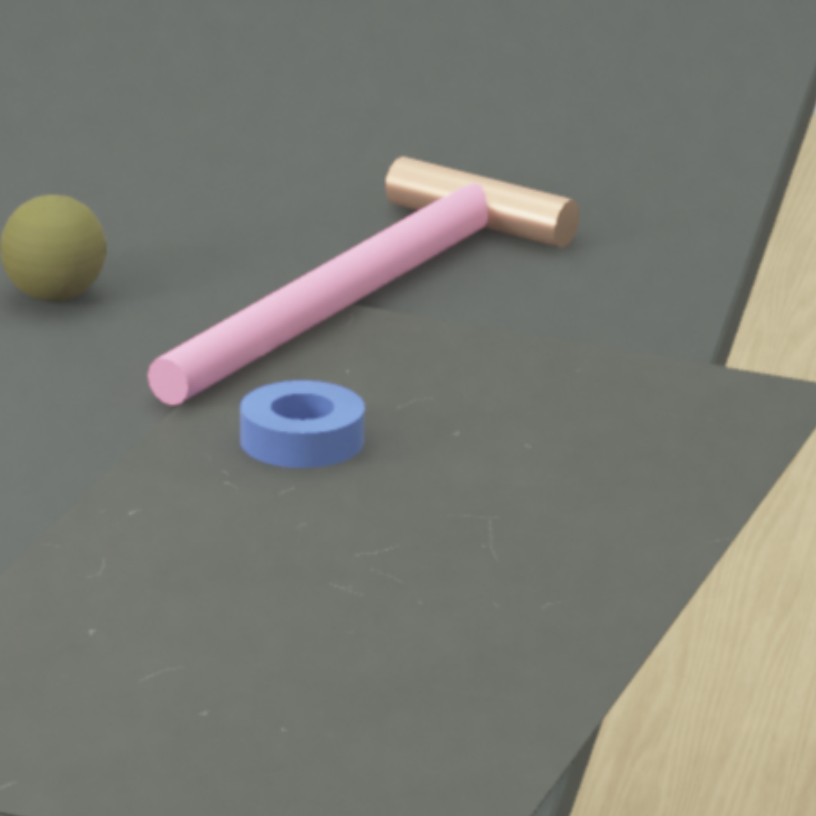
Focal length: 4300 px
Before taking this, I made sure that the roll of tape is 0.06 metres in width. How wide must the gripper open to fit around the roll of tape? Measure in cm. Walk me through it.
Physical span = 6.0 cm (given)
Answer: 6.0 cm
